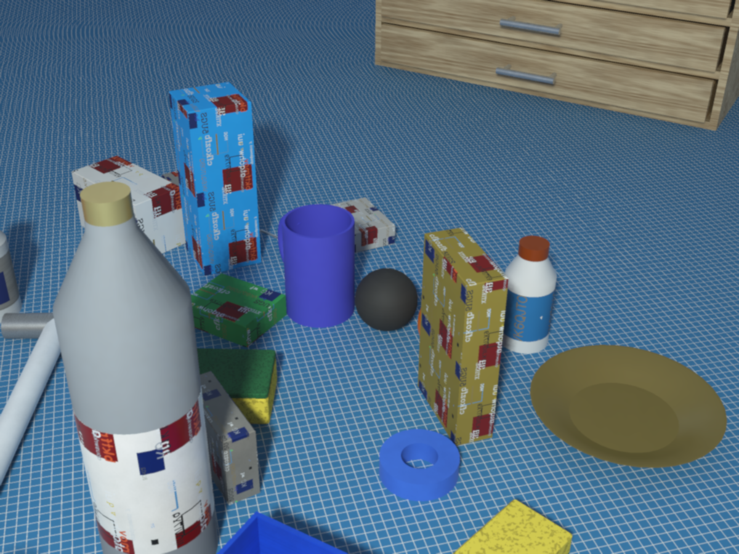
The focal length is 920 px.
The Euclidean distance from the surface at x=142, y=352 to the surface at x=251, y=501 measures 9 inches.
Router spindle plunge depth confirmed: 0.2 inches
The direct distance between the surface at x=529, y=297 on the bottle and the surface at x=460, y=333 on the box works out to 7 inches.
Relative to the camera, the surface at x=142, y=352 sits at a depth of 23 inches.
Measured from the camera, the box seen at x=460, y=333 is 30 inches away.
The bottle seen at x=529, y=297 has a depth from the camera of 36 inches.
